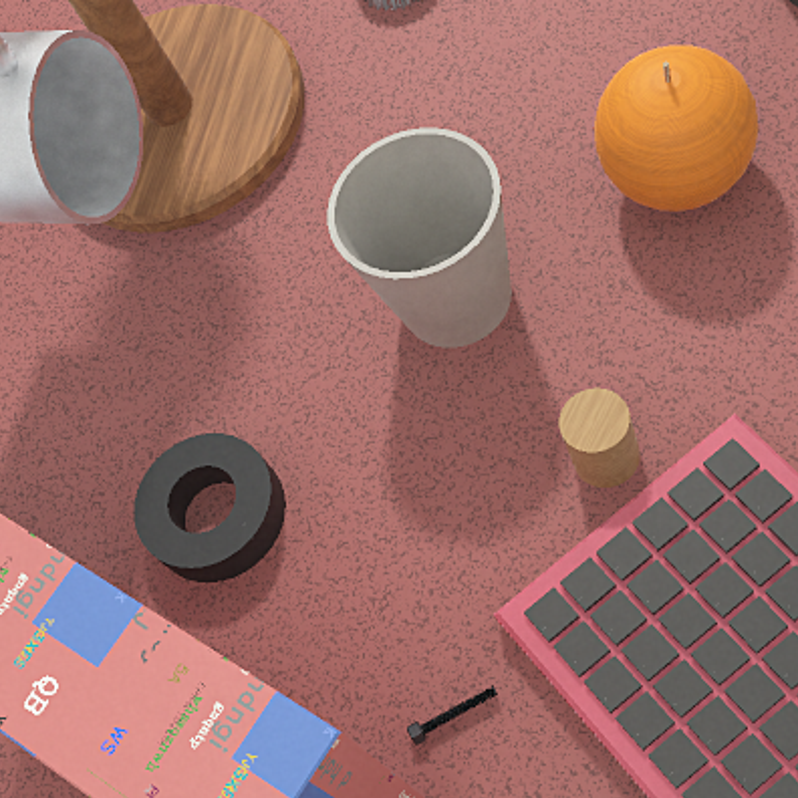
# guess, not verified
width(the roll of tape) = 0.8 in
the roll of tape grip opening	2.5 in
